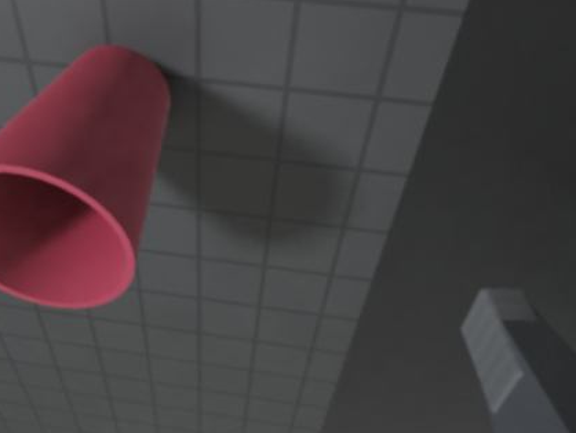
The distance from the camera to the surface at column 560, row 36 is 1069 millimeters.
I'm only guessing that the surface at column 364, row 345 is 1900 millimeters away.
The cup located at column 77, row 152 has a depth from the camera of 182 millimeters.
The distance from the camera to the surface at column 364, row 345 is 1803 millimeters.
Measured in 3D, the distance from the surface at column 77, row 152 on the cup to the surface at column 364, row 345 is 1713 millimeters.
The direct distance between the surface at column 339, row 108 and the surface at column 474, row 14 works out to 896 millimeters.
